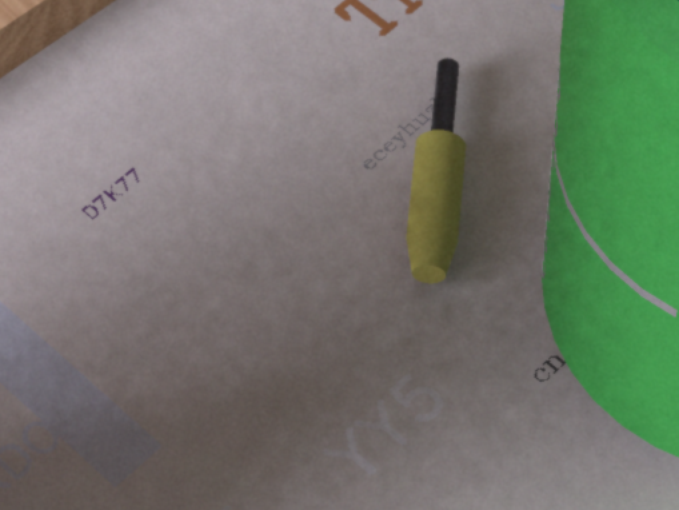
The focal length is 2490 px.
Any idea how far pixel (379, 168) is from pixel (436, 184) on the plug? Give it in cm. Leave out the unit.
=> 1.6
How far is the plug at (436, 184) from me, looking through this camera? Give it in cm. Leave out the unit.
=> 42.6
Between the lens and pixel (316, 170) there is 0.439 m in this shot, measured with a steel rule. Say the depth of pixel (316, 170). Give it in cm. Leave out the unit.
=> 43.9
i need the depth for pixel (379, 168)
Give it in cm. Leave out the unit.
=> 43.9
